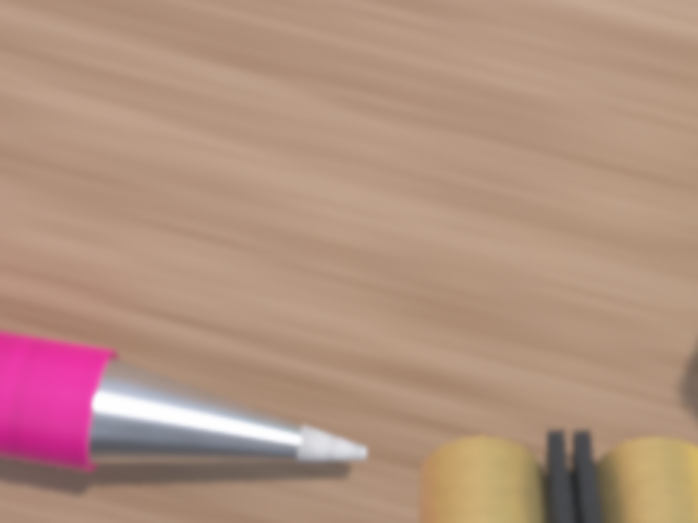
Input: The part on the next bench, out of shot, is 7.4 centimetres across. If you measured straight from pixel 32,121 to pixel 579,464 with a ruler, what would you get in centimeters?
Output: about 7.9 centimetres
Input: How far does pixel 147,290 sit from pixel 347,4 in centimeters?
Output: about 3.9 centimetres
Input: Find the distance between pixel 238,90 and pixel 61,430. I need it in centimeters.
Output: about 4.1 centimetres
